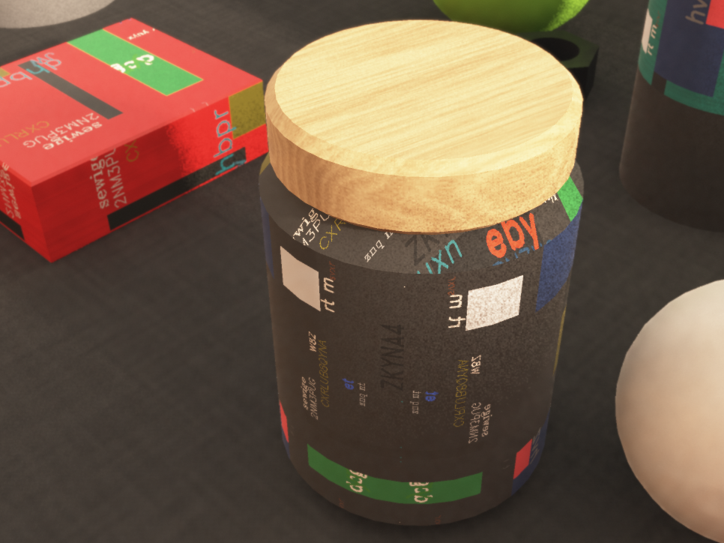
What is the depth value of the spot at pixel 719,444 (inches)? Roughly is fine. 7 inches
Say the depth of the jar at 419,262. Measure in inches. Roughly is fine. 6 inches
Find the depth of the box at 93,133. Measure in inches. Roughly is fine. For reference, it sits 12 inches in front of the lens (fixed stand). 12 inches
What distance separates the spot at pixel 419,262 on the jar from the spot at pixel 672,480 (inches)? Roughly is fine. 3 inches
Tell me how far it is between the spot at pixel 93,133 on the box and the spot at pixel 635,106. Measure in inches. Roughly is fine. 7 inches
